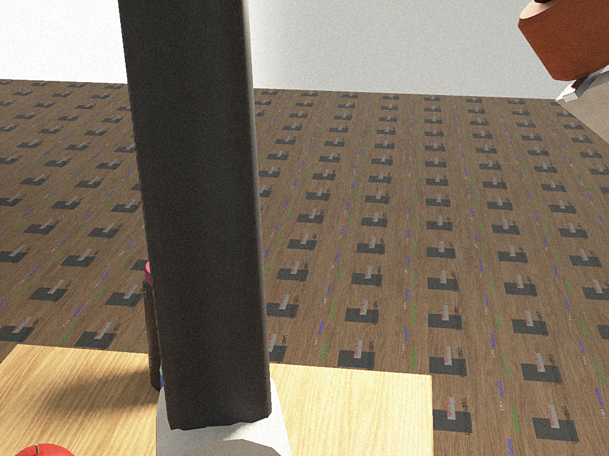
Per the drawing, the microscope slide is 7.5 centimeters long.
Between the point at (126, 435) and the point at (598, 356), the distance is 179.6 centimeters.
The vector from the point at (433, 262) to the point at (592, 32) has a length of 240.2 centimeters.
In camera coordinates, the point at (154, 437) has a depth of 87.9 centimeters.
